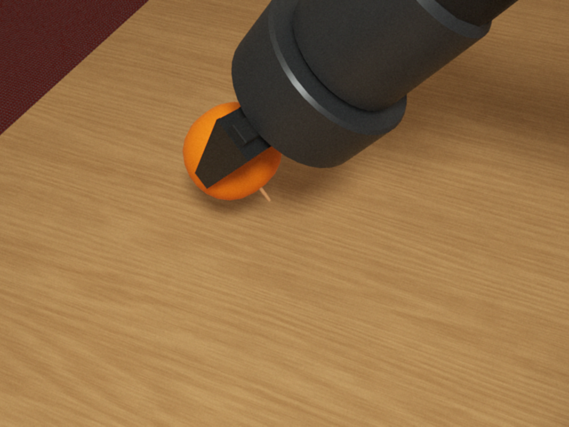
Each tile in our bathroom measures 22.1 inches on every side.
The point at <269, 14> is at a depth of 8 inches.
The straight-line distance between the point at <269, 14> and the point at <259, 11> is 16.2 inches.
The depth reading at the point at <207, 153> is 9.8 inches.
